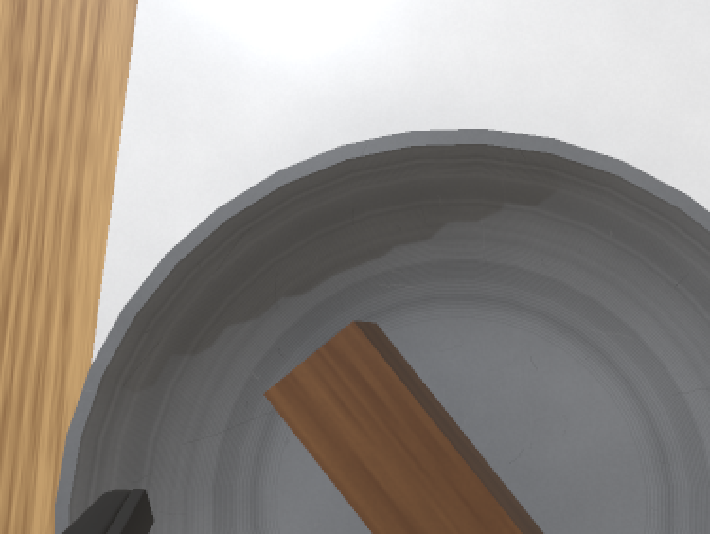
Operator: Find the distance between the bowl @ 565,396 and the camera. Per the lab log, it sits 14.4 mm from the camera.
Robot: 14.4 mm can't be right. It looks like about 14.4 centimetres.
